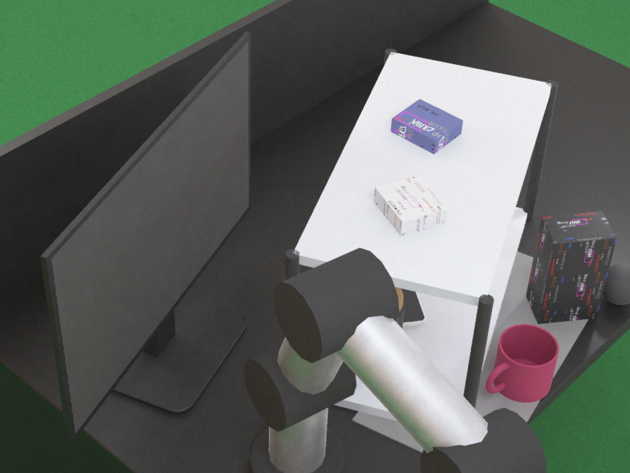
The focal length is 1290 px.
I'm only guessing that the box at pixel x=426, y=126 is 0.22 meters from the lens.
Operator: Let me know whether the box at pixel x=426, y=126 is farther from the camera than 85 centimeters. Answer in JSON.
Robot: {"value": true}
